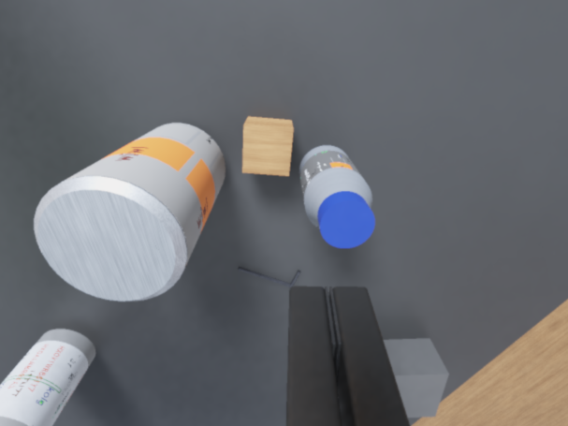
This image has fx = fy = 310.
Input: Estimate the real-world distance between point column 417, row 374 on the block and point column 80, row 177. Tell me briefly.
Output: 12.8 inches or so.
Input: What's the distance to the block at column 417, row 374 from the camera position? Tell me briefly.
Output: Roughly 11.8 inches from the viewpoint.
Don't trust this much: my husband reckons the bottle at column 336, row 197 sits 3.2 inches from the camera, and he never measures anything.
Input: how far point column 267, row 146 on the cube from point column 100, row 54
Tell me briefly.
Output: 5.1 inches
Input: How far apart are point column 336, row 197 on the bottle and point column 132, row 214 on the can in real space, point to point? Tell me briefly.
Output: About 4 inches, straight-line.
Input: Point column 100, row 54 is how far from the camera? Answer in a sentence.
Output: It's about 8.2 inches away.
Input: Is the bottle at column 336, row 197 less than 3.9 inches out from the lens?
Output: nope
